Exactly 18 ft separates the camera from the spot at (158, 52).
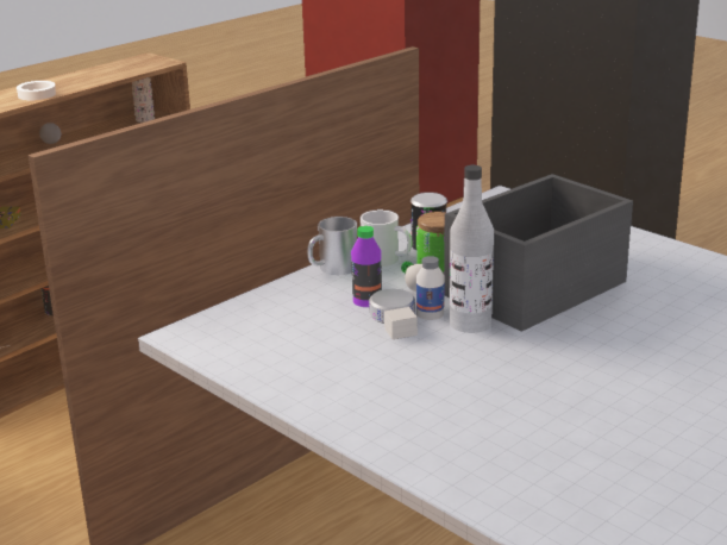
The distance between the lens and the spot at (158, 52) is 18 ft.
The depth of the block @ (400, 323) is 5.5 ft.
